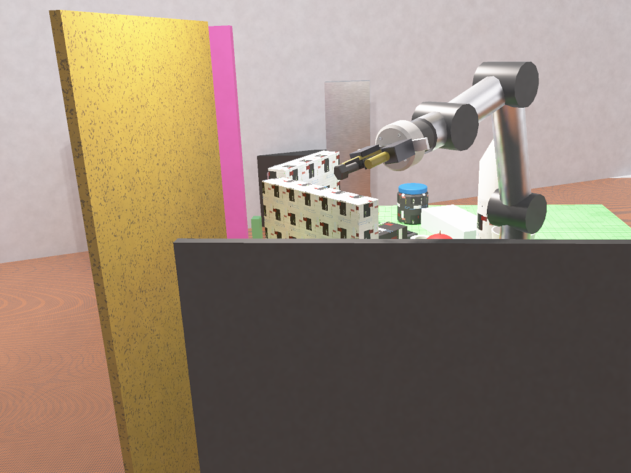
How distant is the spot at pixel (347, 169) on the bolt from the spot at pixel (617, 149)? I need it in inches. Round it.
approximately 221 in
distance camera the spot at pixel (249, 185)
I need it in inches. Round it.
approximately 177 in
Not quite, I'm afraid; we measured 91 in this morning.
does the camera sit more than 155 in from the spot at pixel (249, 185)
no
